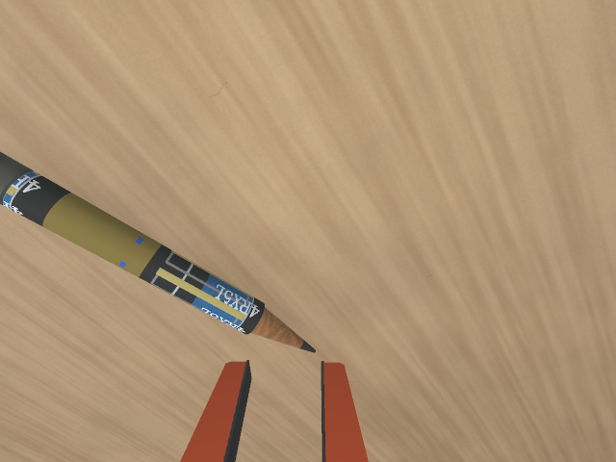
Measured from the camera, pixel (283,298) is 14 cm away.
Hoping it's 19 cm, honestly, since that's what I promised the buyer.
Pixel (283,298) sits 14 cm from the camera.
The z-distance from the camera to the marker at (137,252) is 11 cm.
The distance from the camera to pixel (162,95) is 10 cm.
